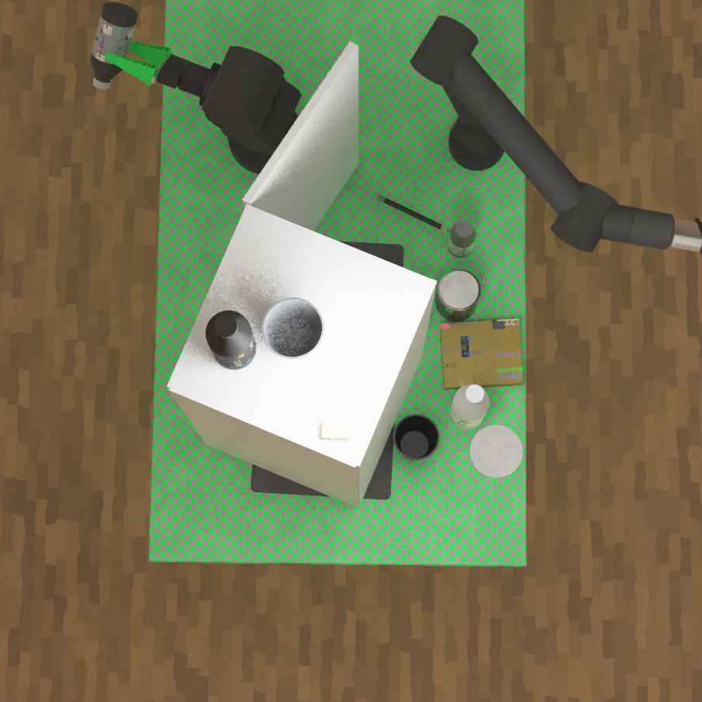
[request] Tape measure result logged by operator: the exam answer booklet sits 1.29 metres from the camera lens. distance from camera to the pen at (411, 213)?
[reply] 3.34 metres
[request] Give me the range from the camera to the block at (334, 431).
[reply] 2.62 metres
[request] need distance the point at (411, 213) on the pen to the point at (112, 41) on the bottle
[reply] 0.61 metres
